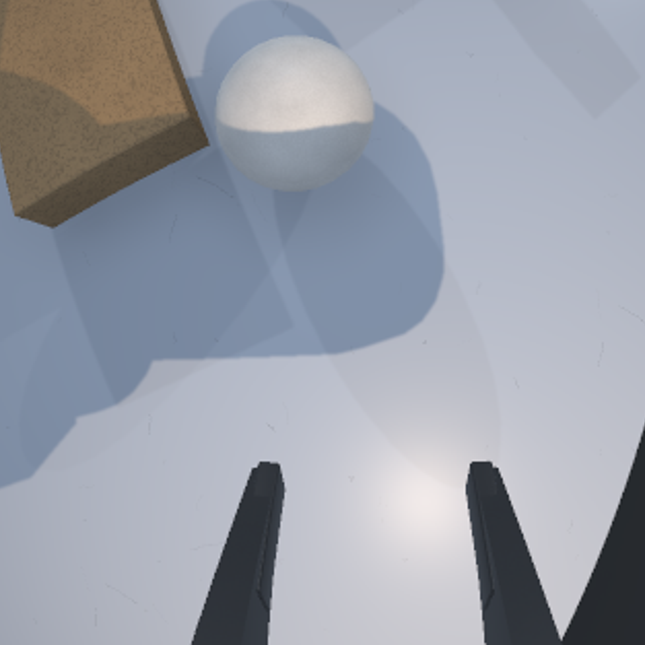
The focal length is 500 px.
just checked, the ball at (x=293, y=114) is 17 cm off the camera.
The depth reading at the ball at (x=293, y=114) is 17 cm.
